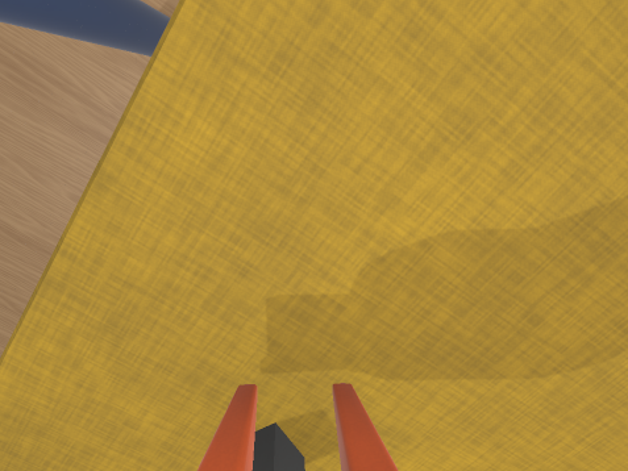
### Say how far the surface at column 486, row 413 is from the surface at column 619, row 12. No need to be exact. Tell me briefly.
Close to 14 centimetres.

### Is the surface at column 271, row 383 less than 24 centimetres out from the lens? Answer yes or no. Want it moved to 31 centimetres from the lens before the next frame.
Yes.

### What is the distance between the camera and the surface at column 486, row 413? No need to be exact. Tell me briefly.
It's about 15 centimetres away.

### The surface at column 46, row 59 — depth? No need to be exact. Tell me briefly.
It's about 79 centimetres away.

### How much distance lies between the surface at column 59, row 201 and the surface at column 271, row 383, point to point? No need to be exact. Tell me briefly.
Just about 104 centimetres.

